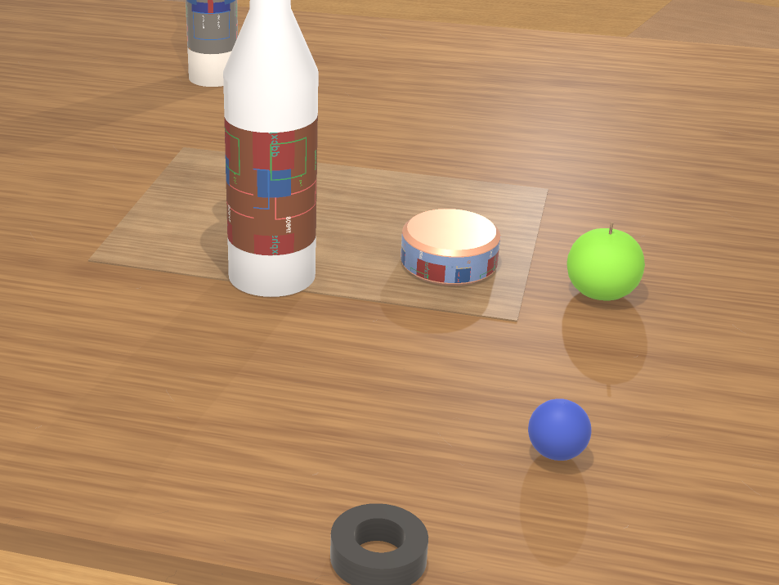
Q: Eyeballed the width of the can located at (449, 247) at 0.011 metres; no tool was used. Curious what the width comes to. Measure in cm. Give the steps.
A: Distance from the camera ≈ 107.8 cm
Opposite edges: (401, 244), (499, 249)
Size in pixels = √((499 - 401)² + (249 - 244)²) = 98 px
Focal length ≈ 1260 px
Real size = distance from the camera · size in pixels / focal length = 107.8 · 98 / 1260 = 8.4 cm
